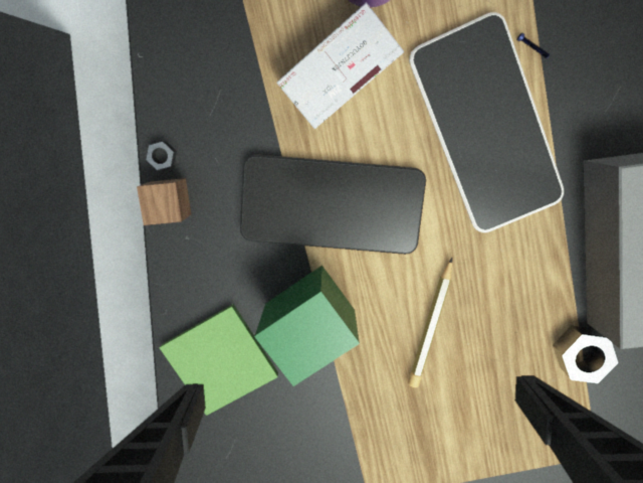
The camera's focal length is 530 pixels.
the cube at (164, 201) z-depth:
15.5 in
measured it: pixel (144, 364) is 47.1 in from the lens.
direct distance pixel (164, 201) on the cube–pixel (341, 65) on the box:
6.4 in
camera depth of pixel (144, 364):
47.1 in
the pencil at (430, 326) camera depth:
17.1 in
